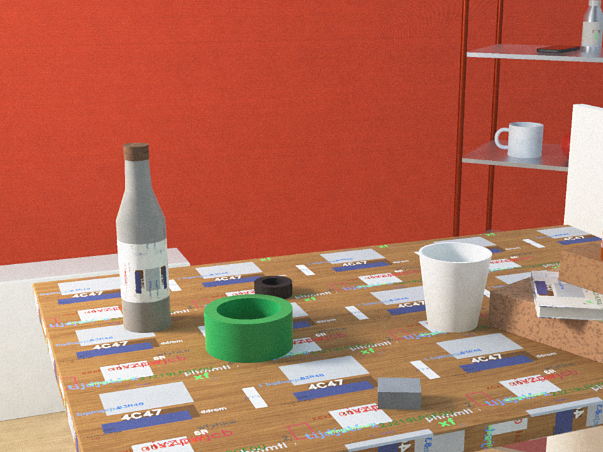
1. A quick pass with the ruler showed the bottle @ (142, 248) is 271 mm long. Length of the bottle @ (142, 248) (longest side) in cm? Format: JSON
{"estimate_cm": 27.1}
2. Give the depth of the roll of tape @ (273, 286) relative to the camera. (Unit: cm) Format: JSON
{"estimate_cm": 150.4}
